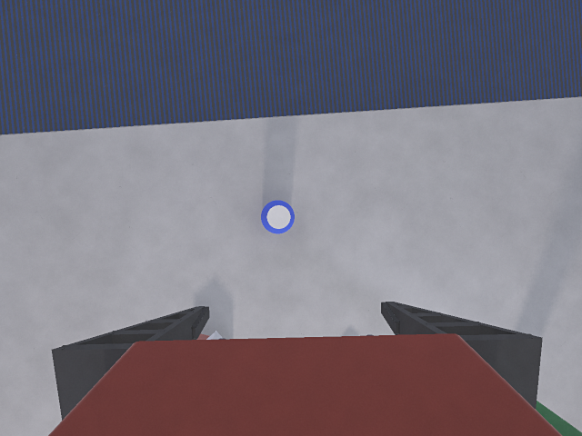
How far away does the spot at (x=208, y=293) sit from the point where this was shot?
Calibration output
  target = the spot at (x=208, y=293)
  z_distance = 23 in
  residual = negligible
23 in
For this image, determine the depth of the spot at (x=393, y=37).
56.4 in
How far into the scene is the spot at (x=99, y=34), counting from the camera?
52.6 in
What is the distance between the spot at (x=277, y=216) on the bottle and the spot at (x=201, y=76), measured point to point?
45.9 in
